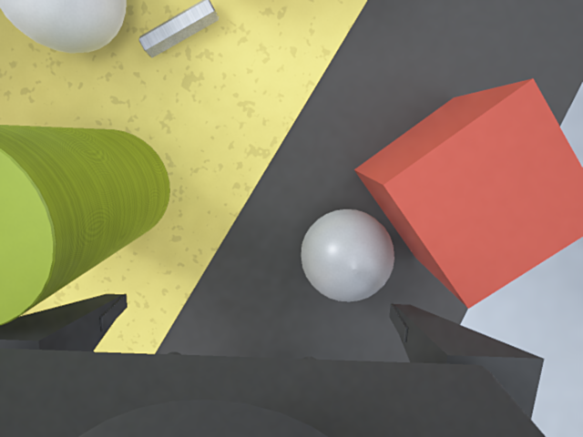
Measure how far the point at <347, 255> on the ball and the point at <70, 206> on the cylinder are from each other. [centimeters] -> Around 9.2 centimetres.
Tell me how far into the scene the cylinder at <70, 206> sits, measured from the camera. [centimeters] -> Around 9.3 centimetres.
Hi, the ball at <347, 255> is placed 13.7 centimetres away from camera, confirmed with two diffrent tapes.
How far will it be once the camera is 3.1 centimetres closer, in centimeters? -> 10.6 centimetres.
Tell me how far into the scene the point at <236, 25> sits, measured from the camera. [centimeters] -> Around 15.4 centimetres.
